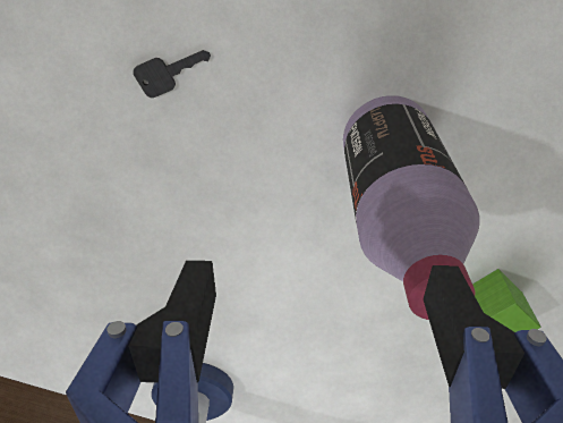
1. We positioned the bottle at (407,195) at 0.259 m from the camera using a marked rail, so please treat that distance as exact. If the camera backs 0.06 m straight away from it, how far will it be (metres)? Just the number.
0.319
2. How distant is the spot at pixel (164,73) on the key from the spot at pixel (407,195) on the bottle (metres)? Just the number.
0.214
